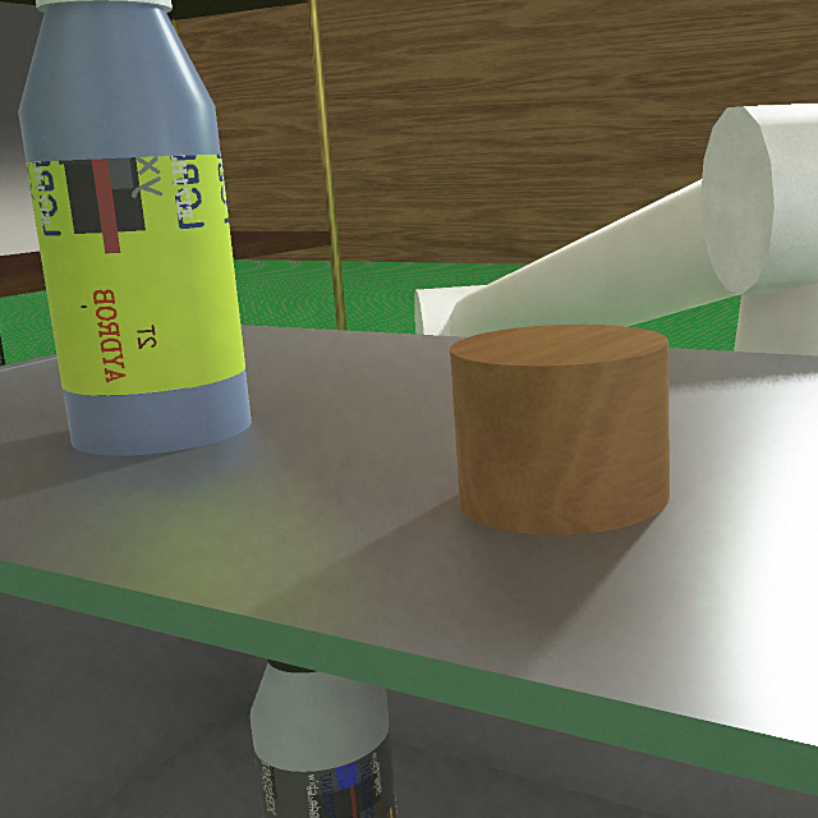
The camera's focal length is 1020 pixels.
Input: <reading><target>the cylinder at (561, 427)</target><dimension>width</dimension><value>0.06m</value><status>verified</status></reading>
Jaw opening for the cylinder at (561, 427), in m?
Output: 0.06
